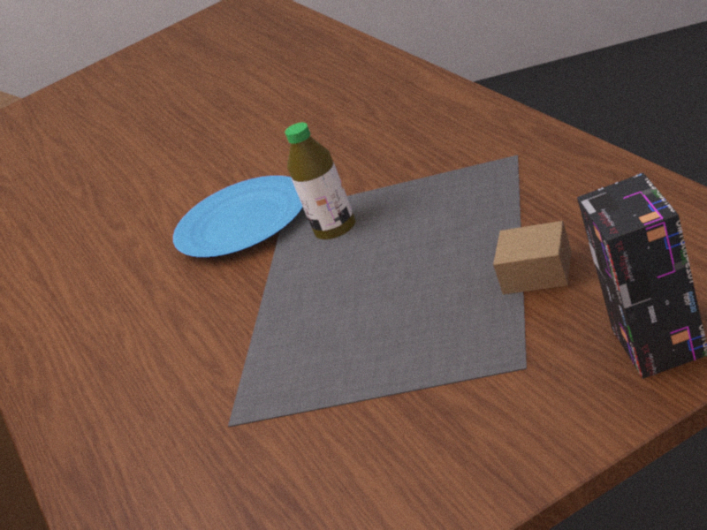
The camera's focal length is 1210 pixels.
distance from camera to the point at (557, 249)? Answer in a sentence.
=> It's about 51.9 inches away.
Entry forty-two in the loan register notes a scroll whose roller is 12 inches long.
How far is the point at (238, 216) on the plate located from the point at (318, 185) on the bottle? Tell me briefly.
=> Looks like 8.4 inches.
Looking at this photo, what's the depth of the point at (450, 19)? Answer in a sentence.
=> The point at (450, 19) sits about 155.3 inches away.
